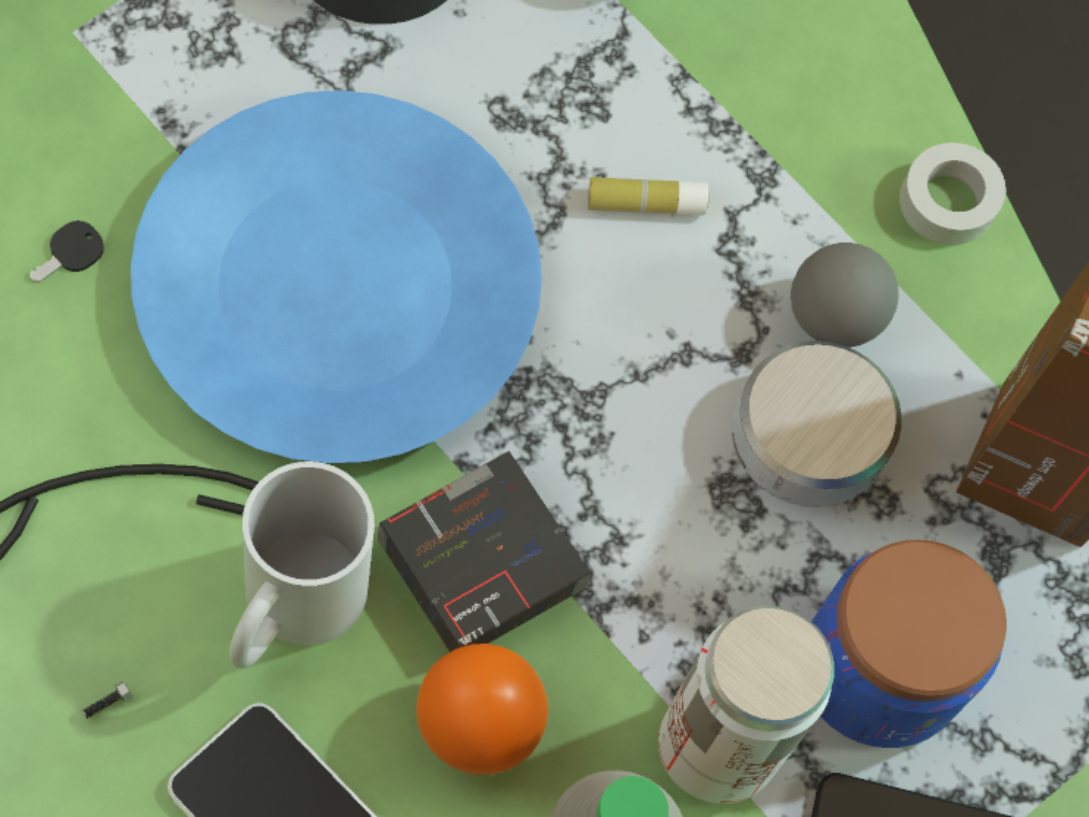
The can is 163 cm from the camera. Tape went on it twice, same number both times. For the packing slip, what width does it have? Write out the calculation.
Depth ≈ 163.0 cm (given)
Opposite edges: (744, 387), (888, 460)
Size in the image = √((888 - 744)² + (460 - 387)²) = 161 px
Focal length ≈ 2490 px
Actual size = depth · size in the image / focal length = 163.0 · 161 / 2490 = 10.5 cm
